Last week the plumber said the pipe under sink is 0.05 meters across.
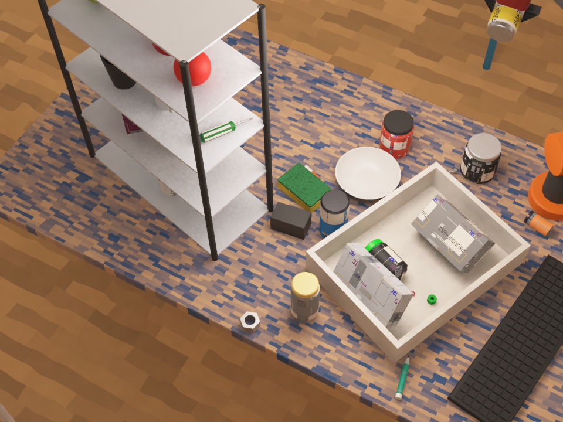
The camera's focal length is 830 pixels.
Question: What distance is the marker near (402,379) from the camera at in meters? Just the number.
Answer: 1.75

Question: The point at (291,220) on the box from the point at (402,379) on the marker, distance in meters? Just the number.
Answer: 0.44

